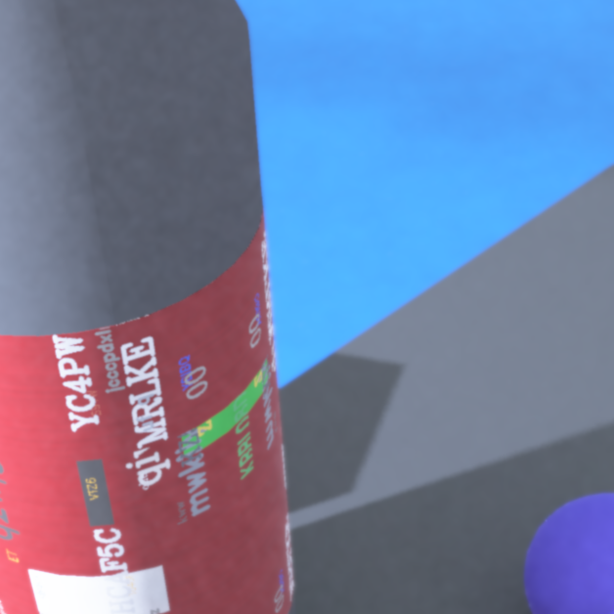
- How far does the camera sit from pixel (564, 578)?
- 32.4 cm.
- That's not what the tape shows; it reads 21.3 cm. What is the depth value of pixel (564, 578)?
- 21.3 cm.
